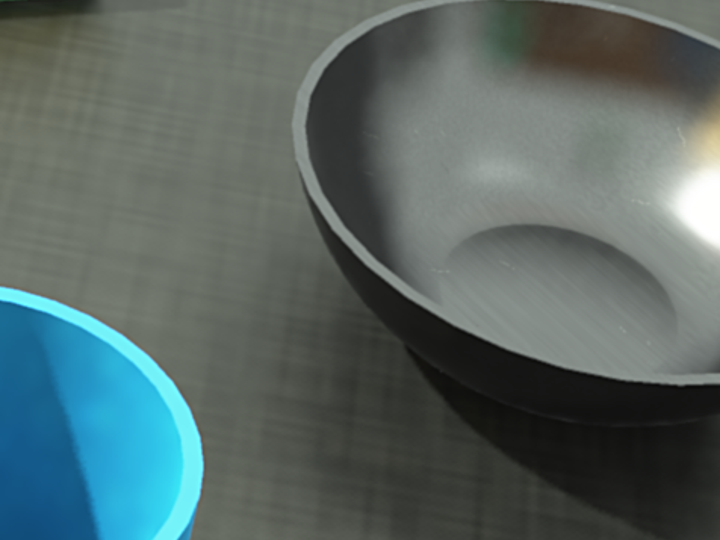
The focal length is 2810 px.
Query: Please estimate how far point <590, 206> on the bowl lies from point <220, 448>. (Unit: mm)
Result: 134 millimeters.
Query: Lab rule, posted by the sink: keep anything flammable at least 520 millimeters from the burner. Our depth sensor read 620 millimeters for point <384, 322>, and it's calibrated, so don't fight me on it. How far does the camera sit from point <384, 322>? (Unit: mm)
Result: 620 millimeters.
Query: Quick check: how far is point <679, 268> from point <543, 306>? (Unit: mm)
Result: 41 millimeters.
